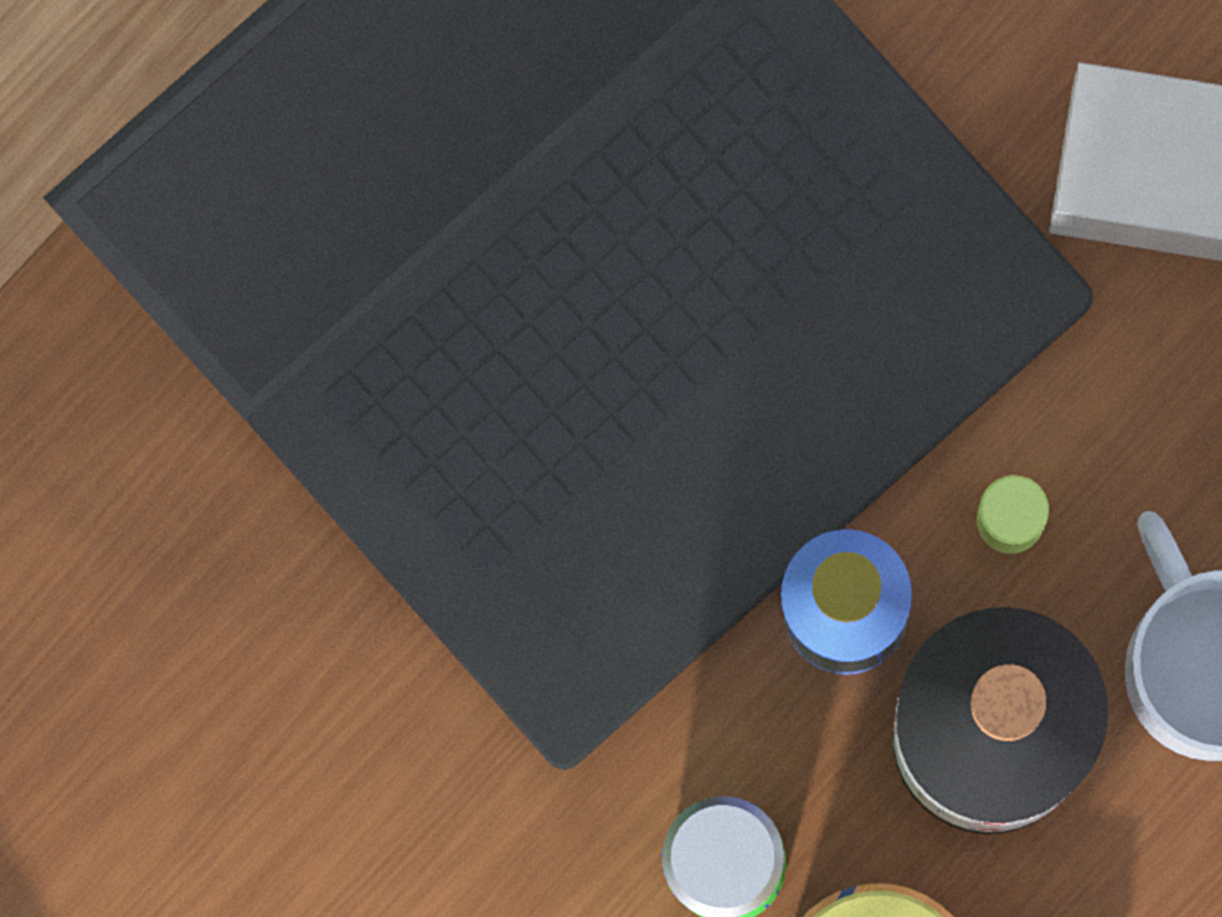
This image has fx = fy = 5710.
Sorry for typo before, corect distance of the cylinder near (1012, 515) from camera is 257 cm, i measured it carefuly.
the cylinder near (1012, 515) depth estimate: 257 cm
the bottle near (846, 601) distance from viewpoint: 246 cm
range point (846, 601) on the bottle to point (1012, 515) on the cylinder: 14 cm
